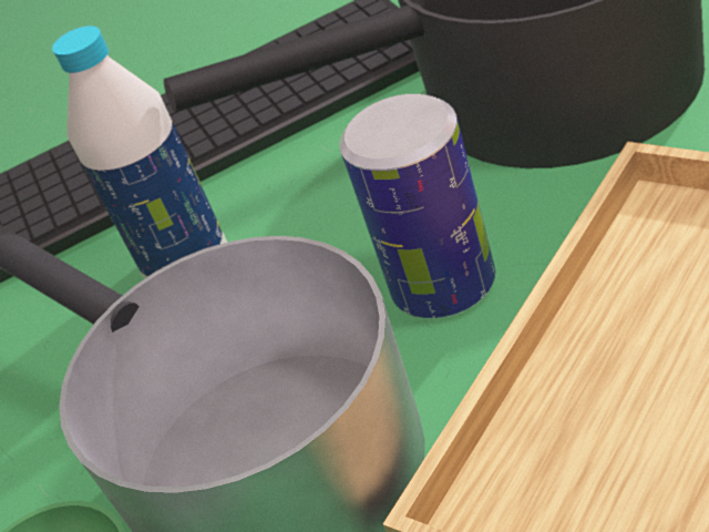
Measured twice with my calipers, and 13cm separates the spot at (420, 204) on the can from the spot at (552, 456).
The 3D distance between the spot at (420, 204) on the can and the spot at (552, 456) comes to 13cm.
